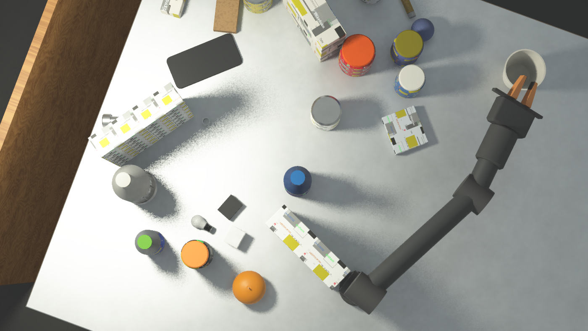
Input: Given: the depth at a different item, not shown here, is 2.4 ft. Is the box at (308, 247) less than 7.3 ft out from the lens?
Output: no
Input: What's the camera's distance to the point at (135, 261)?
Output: 9.8 ft
